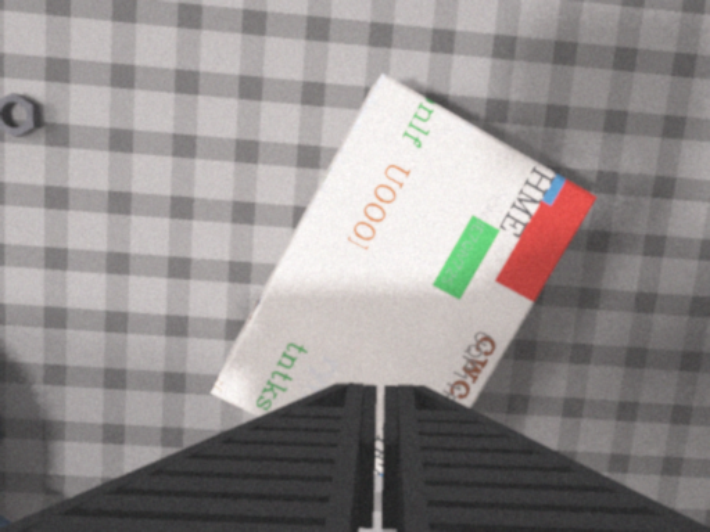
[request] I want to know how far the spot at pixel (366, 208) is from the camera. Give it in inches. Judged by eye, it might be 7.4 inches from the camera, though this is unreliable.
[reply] 5.8 inches.
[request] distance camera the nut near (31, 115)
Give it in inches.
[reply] 6.6 inches.
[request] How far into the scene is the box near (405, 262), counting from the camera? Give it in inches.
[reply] 5.9 inches.
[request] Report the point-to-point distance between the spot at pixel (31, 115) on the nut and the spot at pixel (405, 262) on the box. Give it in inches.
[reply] 4.1 inches.
